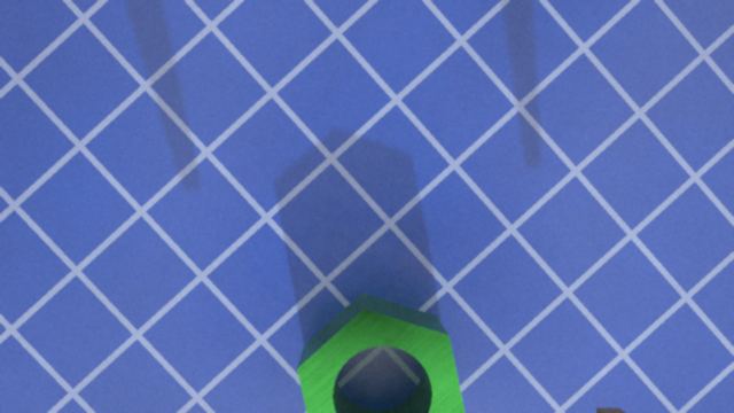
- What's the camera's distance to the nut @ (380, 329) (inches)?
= 5.4
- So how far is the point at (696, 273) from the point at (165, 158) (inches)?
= 6.1
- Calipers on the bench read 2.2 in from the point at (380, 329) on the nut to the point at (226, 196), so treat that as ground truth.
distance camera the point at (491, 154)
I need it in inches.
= 6.1
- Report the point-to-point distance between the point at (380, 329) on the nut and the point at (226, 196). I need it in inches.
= 2.2
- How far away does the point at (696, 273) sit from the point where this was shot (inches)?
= 6.2
